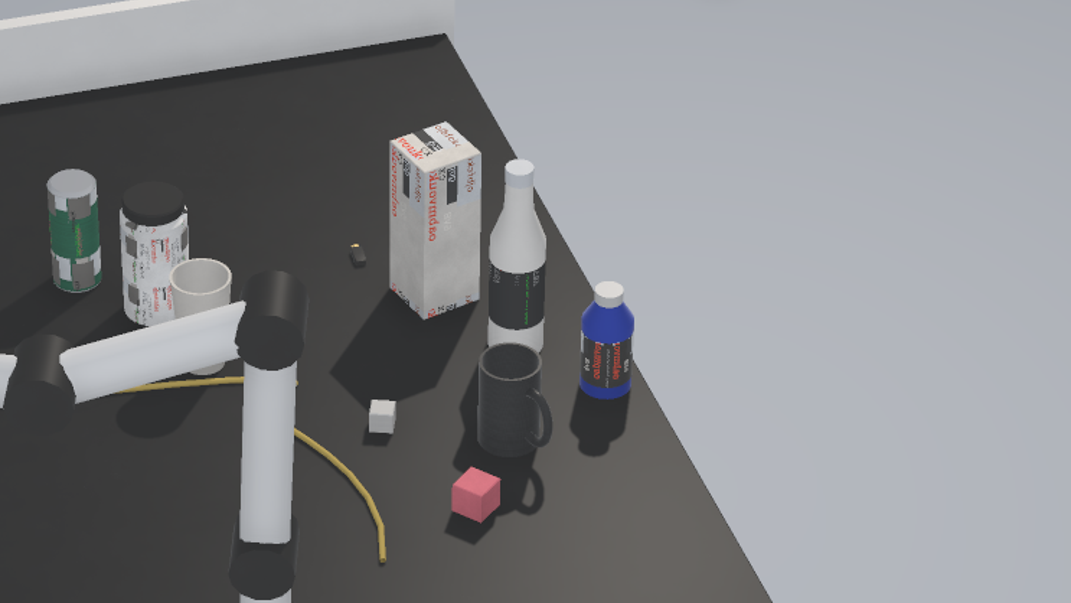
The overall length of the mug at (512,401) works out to 0.12 metres.
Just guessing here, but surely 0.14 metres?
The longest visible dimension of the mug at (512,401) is 0.12 metres.
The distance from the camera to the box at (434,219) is 4.14 metres.
